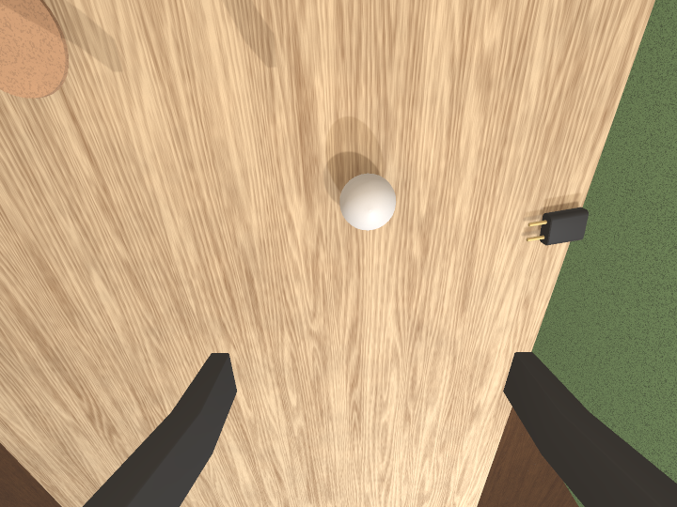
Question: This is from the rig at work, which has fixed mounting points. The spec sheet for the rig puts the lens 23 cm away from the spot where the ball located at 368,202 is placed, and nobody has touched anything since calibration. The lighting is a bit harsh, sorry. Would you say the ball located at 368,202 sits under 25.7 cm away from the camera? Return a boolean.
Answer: true

